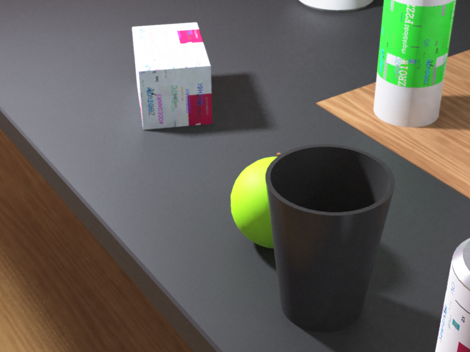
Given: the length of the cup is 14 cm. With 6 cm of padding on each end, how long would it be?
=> 26 cm
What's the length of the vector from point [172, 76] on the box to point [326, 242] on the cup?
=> 35 cm
